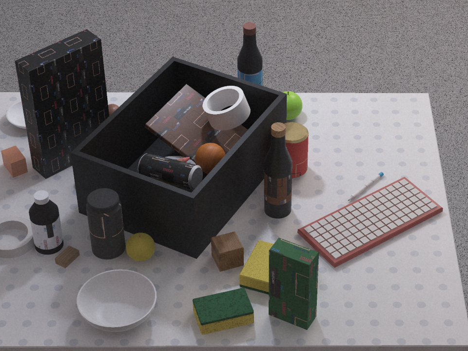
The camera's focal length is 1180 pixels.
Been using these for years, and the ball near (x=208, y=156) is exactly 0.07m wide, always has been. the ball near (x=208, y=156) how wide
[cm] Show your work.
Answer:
Real size ≈ 7.0 cm (given)
So the width is 7.0 cm.
